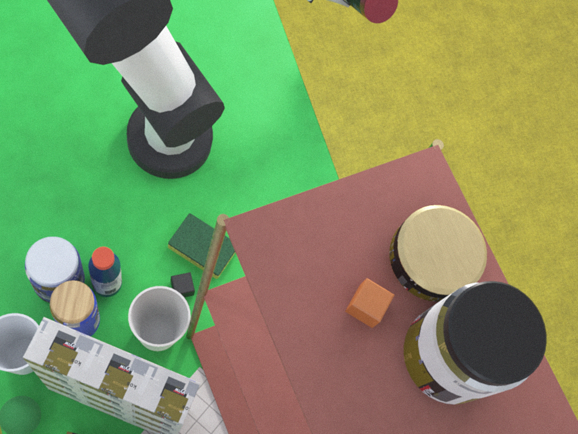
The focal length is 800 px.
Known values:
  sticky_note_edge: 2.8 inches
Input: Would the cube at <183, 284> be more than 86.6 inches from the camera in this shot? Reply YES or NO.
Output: NO
